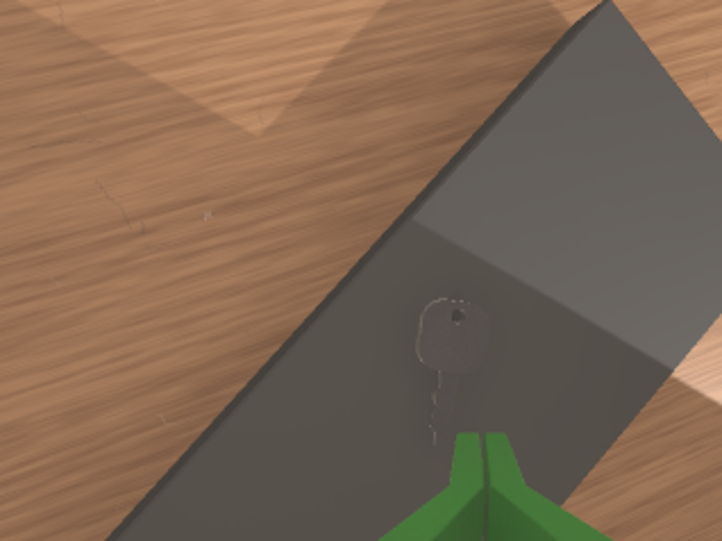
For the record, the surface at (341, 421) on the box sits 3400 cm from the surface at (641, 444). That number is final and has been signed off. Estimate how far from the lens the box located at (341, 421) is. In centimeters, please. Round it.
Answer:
16 cm.
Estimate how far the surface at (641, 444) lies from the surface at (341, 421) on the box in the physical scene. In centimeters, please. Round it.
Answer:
I think there's been a mix-up: it looks like 11 cm, not 3400 cm.
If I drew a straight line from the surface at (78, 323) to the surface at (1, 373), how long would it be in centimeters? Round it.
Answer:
2 cm.
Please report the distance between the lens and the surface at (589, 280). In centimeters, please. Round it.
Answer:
16 cm.
